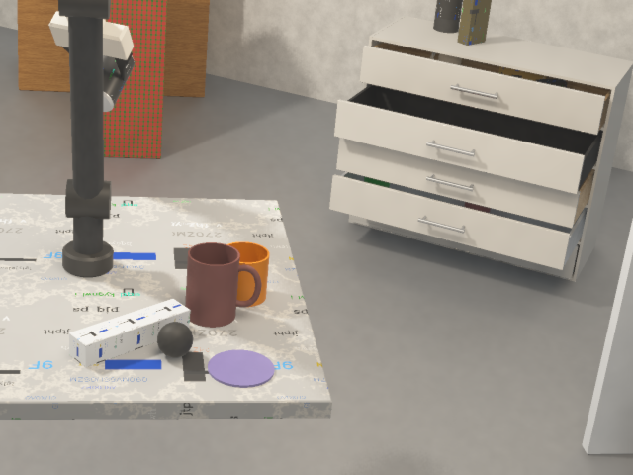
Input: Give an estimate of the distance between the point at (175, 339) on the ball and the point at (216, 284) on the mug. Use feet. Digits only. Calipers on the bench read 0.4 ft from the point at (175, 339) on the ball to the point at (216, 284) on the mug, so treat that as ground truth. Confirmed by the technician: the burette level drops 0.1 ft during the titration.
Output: 0.4
